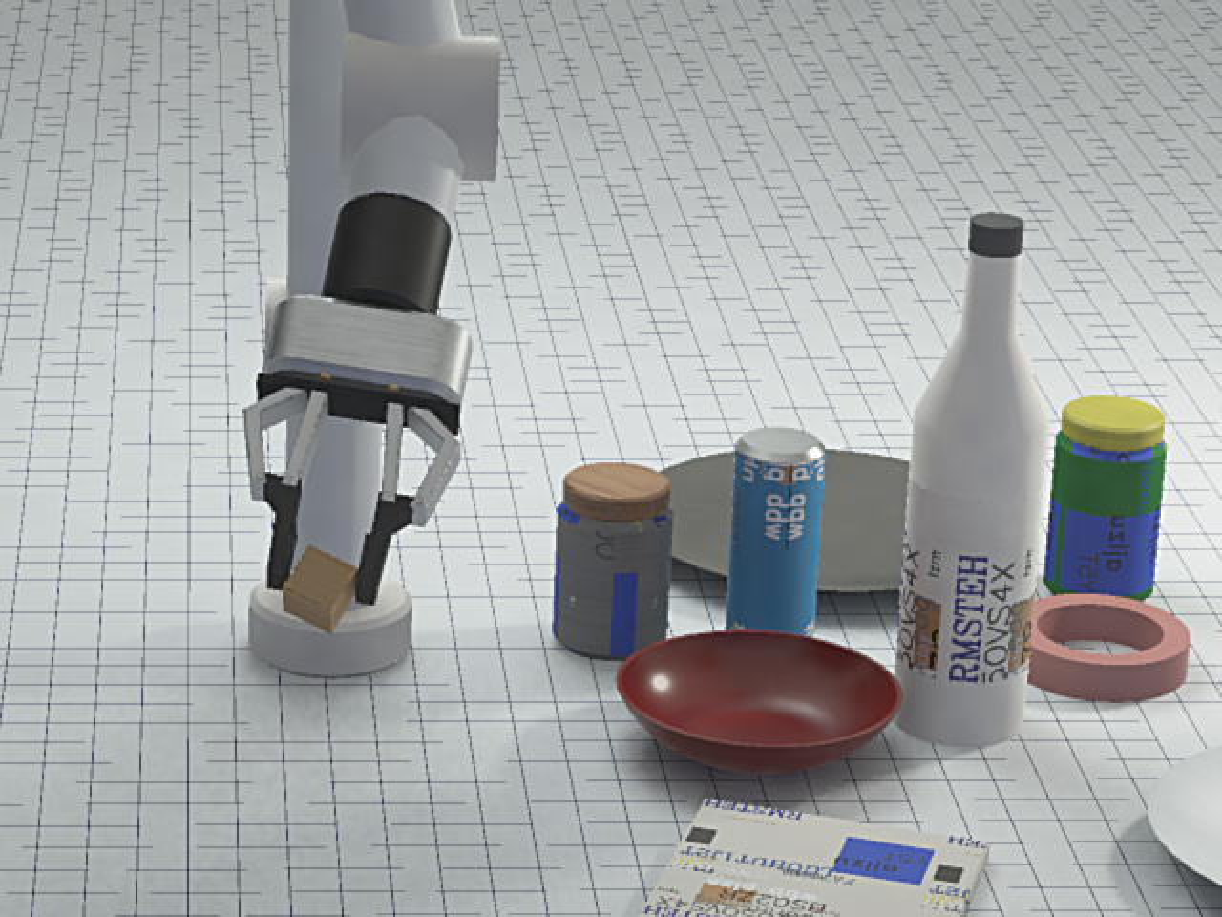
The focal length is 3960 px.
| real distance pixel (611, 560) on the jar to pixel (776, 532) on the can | 0.1 meters |
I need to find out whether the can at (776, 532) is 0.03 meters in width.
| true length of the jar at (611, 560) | 0.12 meters |
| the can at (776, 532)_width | 0.05 meters |
